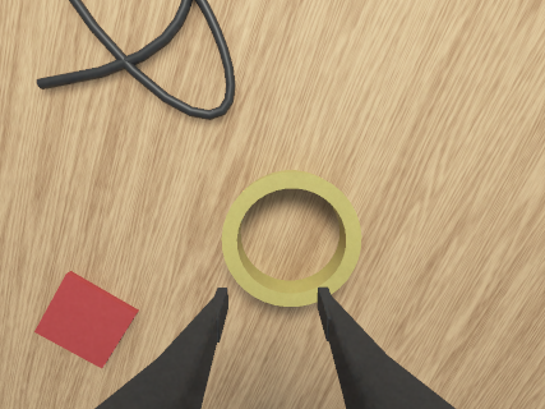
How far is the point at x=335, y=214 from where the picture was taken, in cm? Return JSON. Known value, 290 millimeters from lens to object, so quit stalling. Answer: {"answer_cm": 29}
